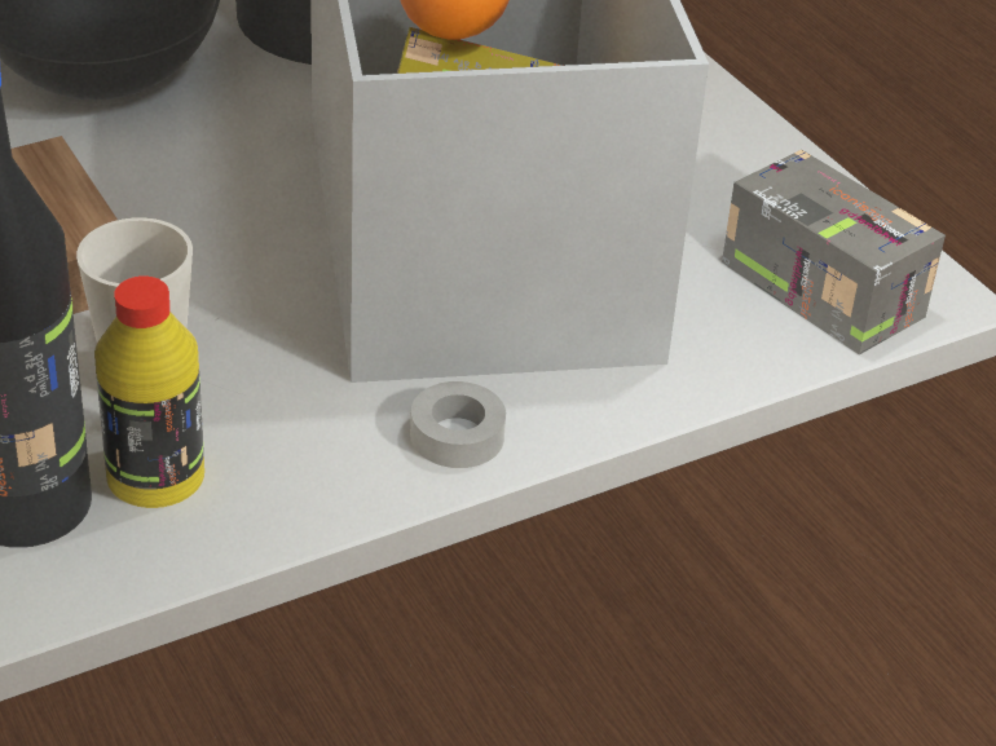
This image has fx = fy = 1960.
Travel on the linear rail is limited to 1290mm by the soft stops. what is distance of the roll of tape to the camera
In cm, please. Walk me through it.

Real size ≈ 5.6 cm
Endpoints: (410, 424), (505, 424)
Size in pixels = 505 - 410 = 95 px
Depth = focal length · real size / size in pixels = 1960 · 5.6 / 95 = 115.5 cm
